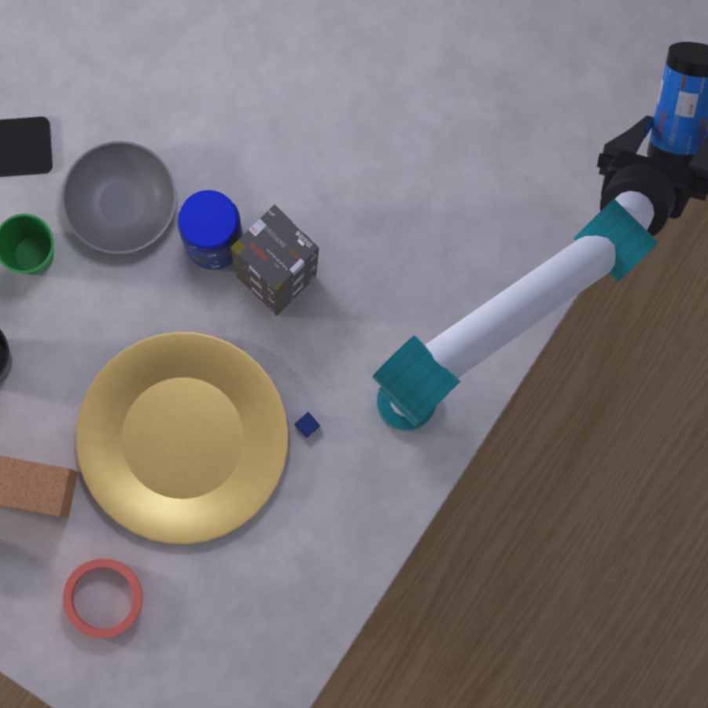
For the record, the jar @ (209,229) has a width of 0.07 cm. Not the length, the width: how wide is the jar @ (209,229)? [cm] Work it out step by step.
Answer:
0.07 cm can't be right, so I'll go by the picture.
Distance from the camera ≈ 203.2 cm
Edges: (181, 237), (239, 222)
Apparent span = √((239 - 181)² + (237 - 222)²) = 60 px
Focal length ≈ 1720 px
True span = distance from the camera · apparent span / focal length = 203.2 · 60 / 1720 = 7.1 cm
